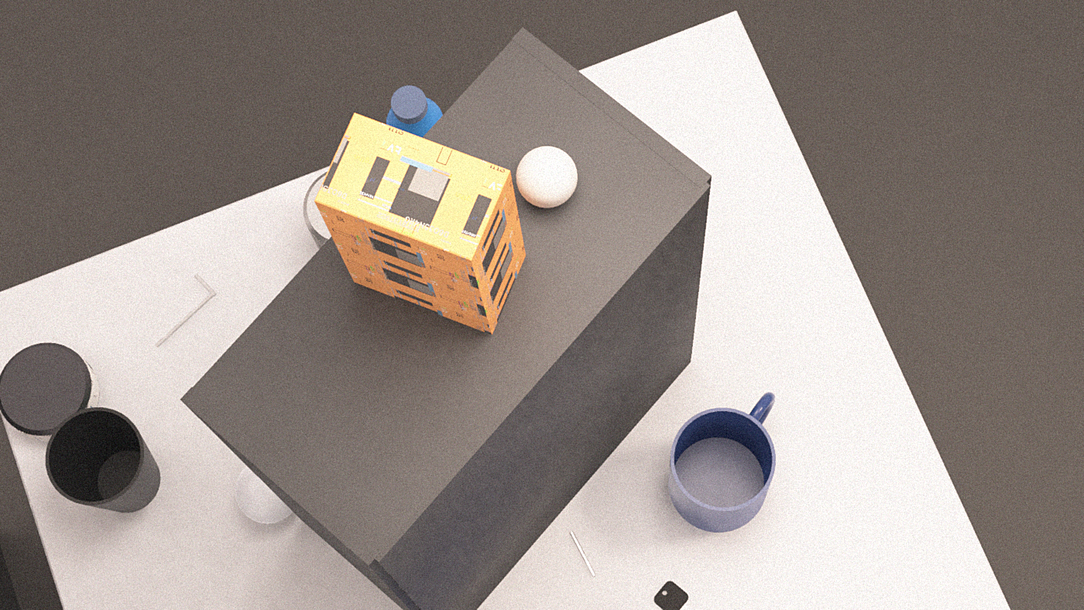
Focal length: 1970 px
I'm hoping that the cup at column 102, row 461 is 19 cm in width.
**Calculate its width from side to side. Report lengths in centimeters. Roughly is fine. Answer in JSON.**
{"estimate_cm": 10}

